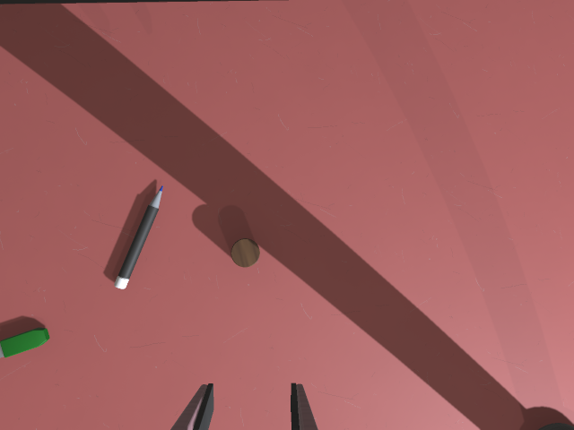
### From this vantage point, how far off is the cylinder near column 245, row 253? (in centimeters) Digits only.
29.1

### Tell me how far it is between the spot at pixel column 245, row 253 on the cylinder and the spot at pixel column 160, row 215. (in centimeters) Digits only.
8.6

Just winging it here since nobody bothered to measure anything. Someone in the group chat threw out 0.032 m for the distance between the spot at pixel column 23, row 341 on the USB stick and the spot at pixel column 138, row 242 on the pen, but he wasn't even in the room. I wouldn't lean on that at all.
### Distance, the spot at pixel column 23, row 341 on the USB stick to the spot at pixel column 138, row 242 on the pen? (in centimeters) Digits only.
11.8

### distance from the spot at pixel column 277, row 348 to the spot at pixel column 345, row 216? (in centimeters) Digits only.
14

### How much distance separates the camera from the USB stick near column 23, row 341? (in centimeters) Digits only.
27.7

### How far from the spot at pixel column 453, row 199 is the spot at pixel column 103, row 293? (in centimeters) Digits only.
34.4

